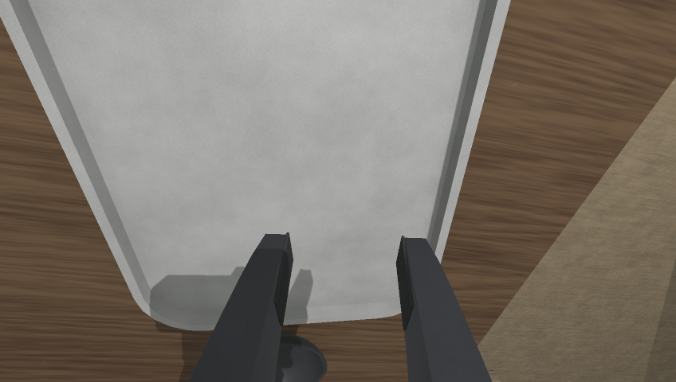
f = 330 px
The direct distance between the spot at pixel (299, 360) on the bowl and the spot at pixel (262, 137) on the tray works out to 9.1 inches.
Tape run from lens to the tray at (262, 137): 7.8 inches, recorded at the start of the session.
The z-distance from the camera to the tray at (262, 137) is 7.8 inches.
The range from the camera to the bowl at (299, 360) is 12.9 inches.
